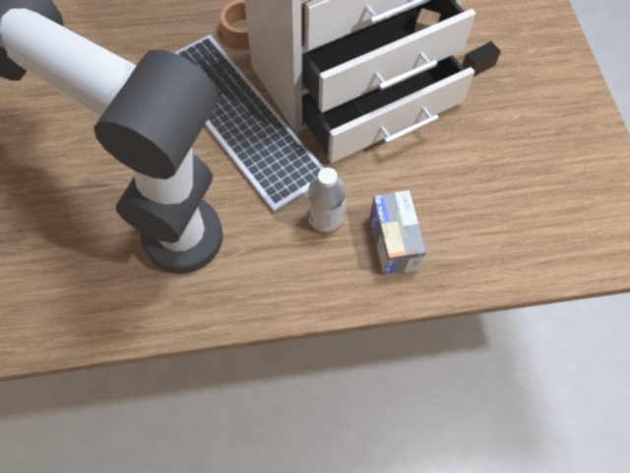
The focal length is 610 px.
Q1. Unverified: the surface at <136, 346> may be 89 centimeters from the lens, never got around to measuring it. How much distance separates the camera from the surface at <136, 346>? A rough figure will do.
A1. Around 103 centimeters

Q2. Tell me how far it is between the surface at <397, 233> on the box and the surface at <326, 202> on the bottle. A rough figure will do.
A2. Around 13 centimeters

